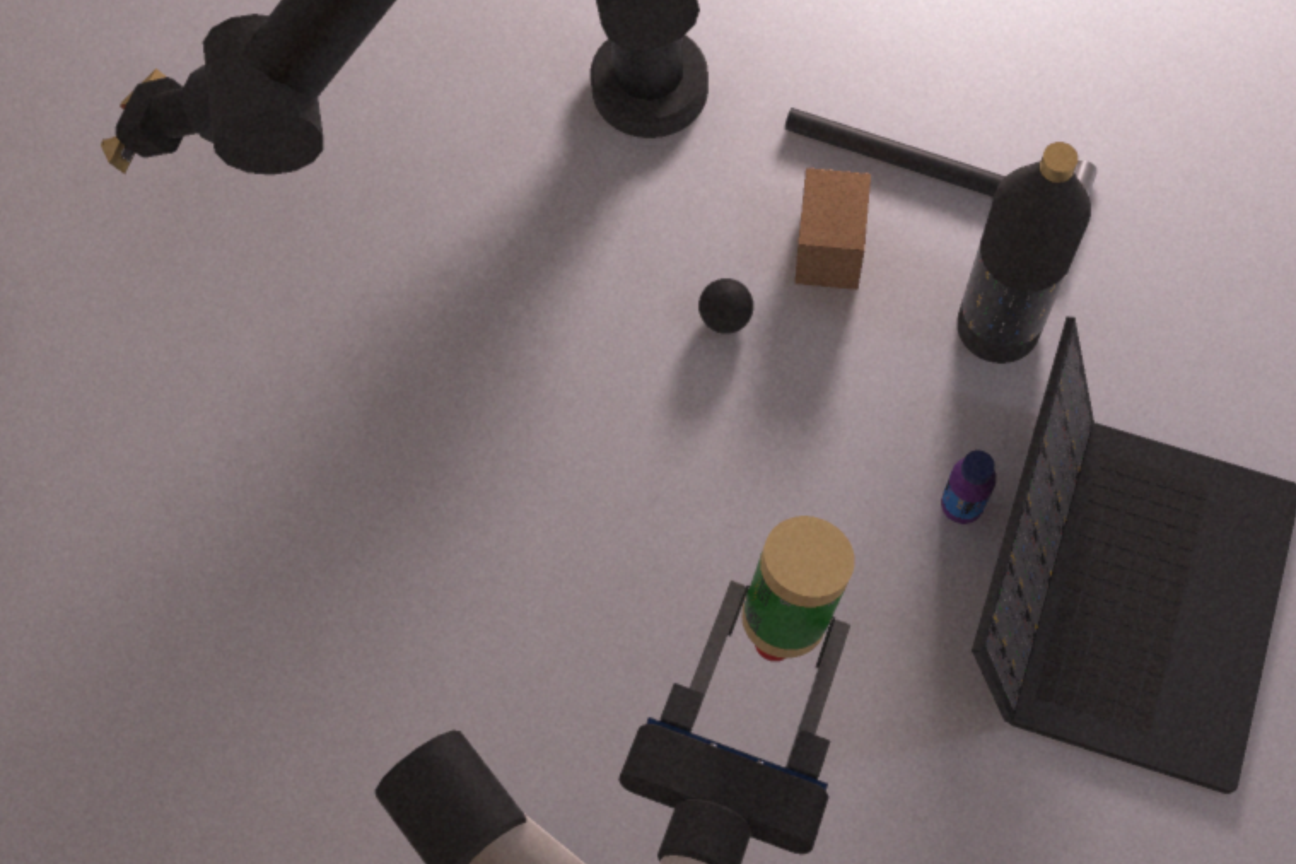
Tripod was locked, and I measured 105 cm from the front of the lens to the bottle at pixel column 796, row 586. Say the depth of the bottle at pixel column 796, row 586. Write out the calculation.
Distance = 105.0 cm (given)
There's nothing to calculate: the depth is 105.0 cm.
